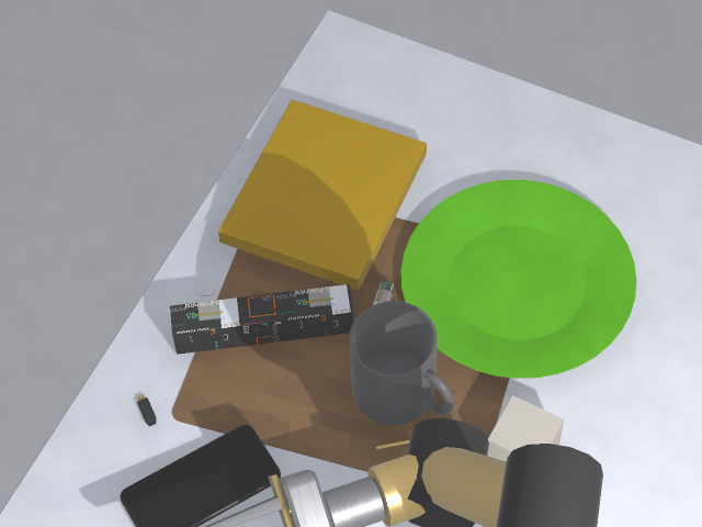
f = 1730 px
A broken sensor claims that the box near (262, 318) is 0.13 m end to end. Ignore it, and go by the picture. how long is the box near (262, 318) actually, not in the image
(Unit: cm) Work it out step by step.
Depth ~ 187.9 cm
Opposite edges: (173, 330), (352, 308)
Size in the image = sqrt((352 - 173)**2 + (330 - 308)**2) = 180 px
Real size = depth * size in the image / focal length = 187.9 * 180 / 1730 = 19.6 cm
